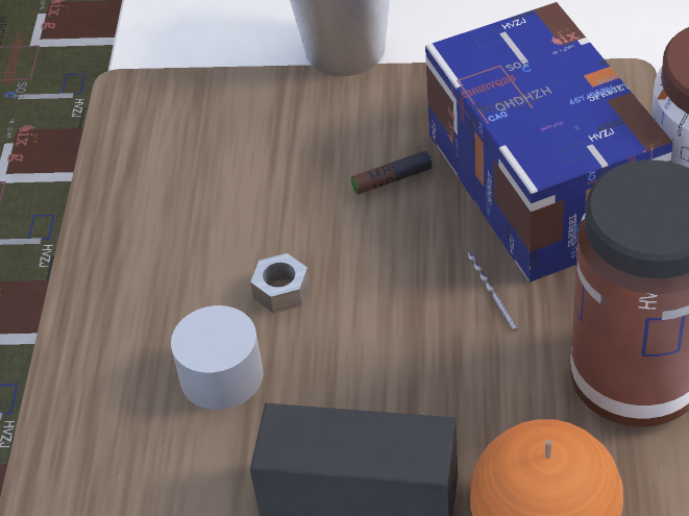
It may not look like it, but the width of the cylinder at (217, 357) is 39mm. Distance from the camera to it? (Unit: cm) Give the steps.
True size ≈ 3.9 cm (your figure)
Opposite edges: (176, 367), (258, 347)
Size in pixels = sqrt((258 - 176)^2 + (367 - 347)^2) = 84 px
Focal length ≈ 1540 px
Depth = focal length * true size / size in pixels = 1540 * 3.9 / 84 = 71.5 cm
